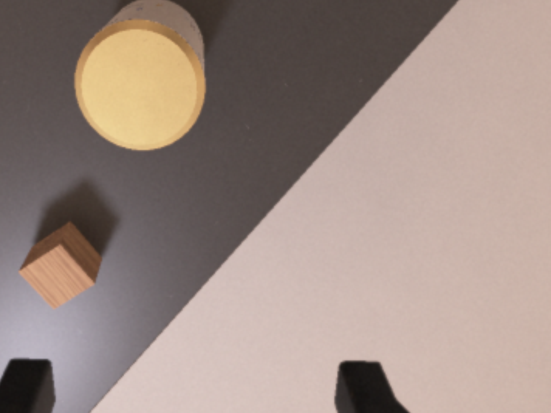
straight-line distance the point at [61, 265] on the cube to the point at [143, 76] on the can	18.8cm
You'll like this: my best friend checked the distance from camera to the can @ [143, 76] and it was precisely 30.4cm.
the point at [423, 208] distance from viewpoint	123cm
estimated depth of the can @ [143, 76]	30.4cm
